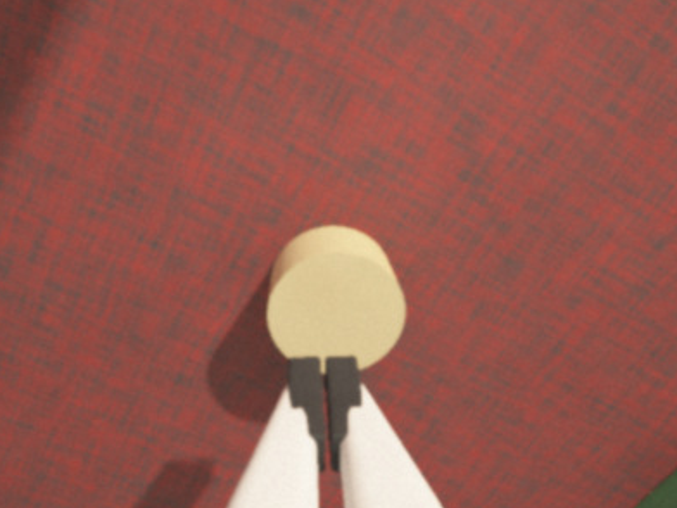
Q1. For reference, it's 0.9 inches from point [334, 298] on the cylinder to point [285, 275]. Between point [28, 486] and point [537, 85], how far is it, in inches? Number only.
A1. 13.4

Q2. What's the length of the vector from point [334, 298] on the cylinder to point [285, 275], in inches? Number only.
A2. 0.9

